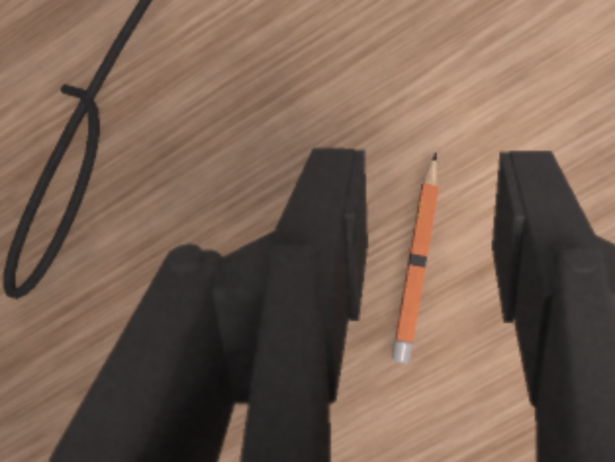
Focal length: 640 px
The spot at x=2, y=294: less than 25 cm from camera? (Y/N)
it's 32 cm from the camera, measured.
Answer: N
